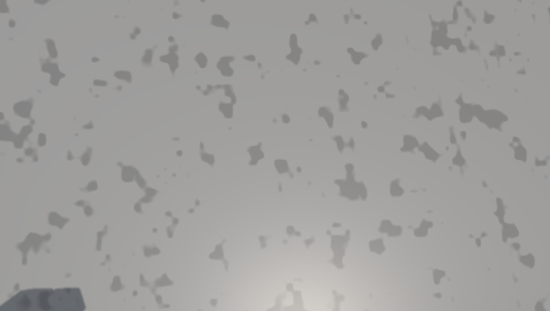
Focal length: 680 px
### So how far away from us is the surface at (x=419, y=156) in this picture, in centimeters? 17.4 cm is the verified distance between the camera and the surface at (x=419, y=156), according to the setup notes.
17.4 cm

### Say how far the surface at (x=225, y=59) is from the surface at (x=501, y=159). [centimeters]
7.5 cm

